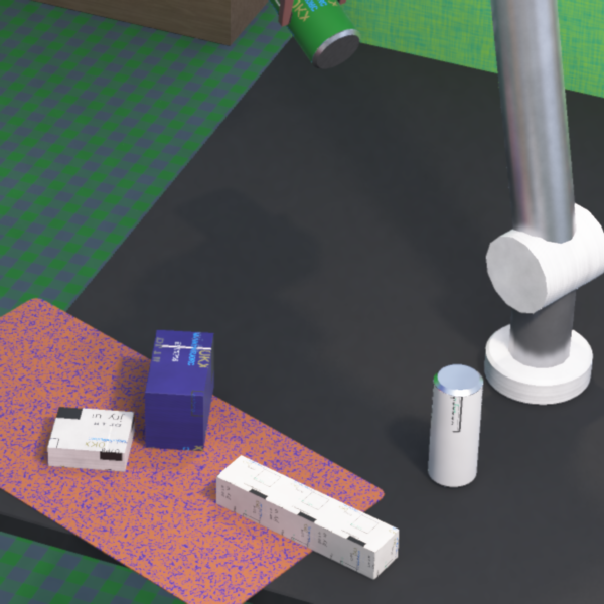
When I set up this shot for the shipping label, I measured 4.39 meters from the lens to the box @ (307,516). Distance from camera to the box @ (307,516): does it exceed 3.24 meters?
yes
